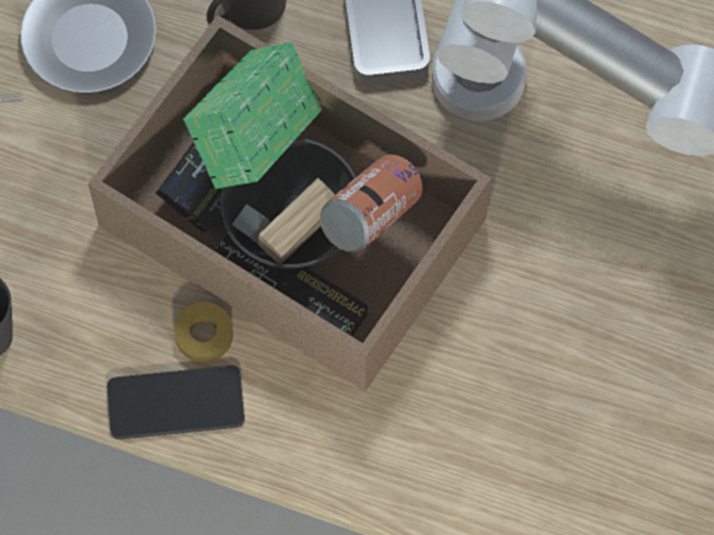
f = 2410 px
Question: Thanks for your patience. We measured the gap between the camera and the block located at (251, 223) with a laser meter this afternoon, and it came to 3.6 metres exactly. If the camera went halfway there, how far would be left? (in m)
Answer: 1.8 metres

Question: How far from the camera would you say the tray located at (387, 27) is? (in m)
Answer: roughly 3.9 metres

